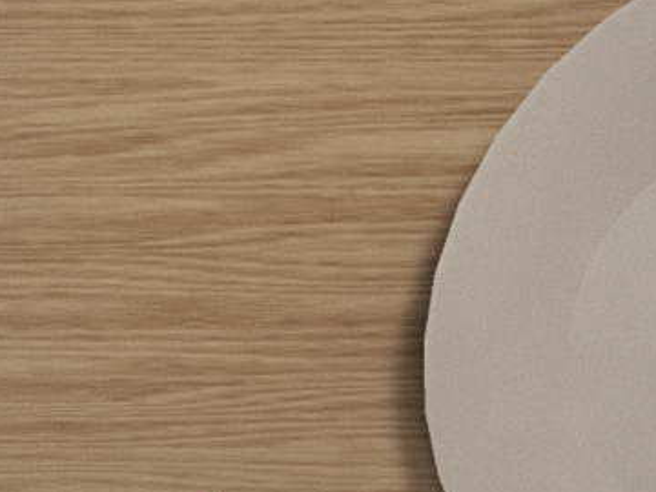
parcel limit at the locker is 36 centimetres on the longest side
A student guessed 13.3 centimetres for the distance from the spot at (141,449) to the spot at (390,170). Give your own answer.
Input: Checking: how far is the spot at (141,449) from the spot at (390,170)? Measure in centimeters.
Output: 12.3 centimetres
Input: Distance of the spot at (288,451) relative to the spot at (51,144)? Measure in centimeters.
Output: 12.5 centimetres
